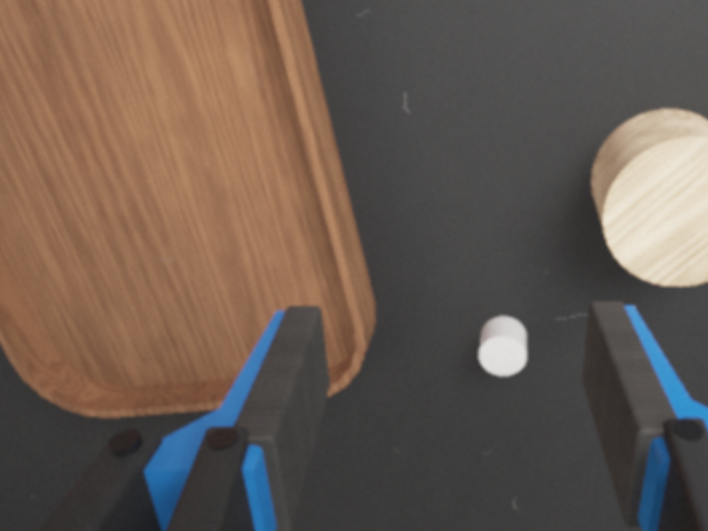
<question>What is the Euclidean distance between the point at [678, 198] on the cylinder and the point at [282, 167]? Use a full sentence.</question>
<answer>The direct distance between the point at [678, 198] on the cylinder and the point at [282, 167] works out to 12.2 centimetres.</answer>
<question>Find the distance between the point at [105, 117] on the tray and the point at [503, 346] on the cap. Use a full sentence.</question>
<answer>The point at [105, 117] on the tray and the point at [503, 346] on the cap are 14.9 centimetres apart.</answer>
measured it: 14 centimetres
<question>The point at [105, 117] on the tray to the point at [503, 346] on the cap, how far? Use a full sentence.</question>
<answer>The 3D distance between the point at [105, 117] on the tray and the point at [503, 346] on the cap comes to 14 centimetres.</answer>
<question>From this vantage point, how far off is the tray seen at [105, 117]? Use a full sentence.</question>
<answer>The camera depth at the tray seen at [105, 117] is 20.1 centimetres.</answer>
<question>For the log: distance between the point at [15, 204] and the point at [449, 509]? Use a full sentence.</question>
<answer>A string stretched from the point at [15, 204] to the point at [449, 509] would measure 18.8 centimetres.</answer>
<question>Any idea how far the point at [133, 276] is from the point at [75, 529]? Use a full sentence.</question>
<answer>In the real scene, the point at [133, 276] and the point at [75, 529] are separated by 14.7 centimetres, point to point.</answer>
